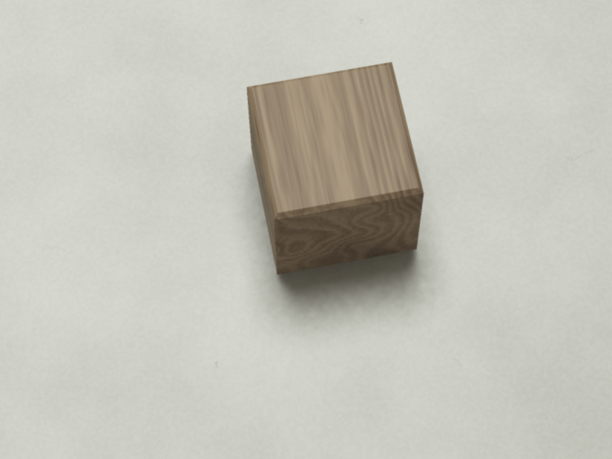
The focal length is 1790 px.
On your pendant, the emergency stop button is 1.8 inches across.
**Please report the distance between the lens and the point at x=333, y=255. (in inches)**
14.4 inches

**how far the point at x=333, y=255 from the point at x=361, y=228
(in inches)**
0.5 inches

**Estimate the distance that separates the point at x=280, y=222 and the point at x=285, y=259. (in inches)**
0.8 inches

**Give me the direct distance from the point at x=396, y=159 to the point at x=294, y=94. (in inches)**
1 inch

